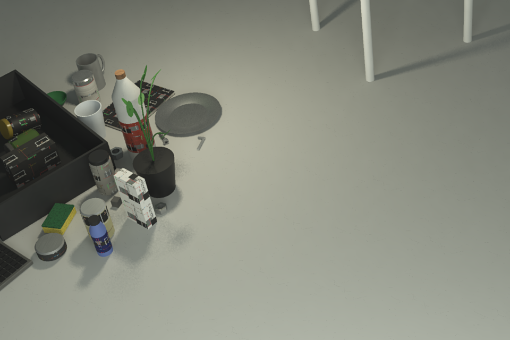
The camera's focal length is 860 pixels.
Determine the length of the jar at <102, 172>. 0.14 m
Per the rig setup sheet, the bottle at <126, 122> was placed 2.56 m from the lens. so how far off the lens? 2.56 m
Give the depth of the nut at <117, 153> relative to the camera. 2.68 m
